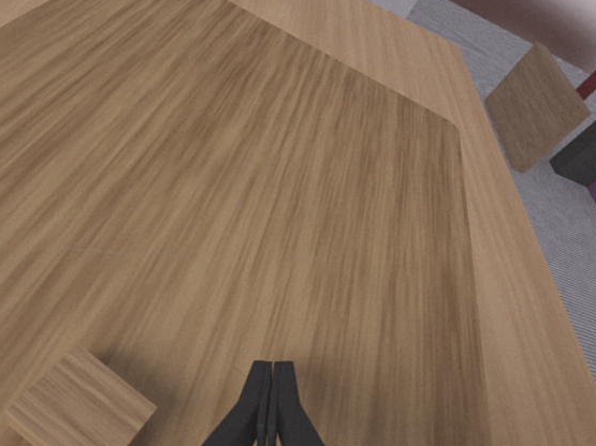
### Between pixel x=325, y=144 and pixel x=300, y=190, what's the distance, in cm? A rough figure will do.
Looks like 5 cm.

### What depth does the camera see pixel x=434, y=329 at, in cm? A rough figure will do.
I'd estimate 21 cm.

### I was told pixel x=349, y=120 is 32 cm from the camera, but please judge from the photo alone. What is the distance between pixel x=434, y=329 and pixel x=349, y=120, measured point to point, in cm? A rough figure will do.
Looks like 15 cm.

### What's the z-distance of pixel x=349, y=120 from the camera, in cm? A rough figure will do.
I'd estimate 30 cm.

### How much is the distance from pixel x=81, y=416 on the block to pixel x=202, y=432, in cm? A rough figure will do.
That's roughly 4 cm.

